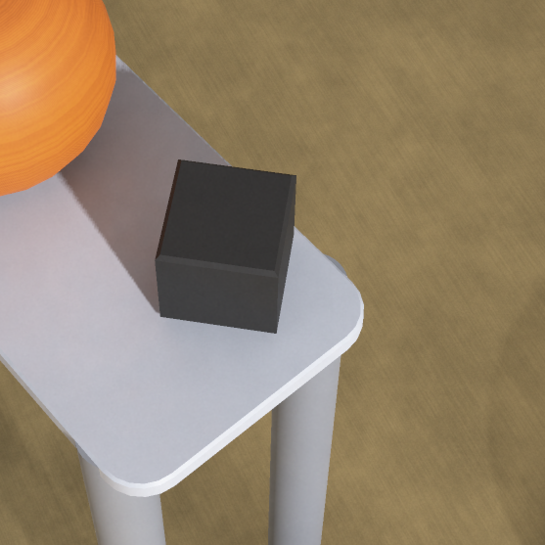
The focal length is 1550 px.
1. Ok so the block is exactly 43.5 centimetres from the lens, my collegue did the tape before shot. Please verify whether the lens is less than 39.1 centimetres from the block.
Nope.
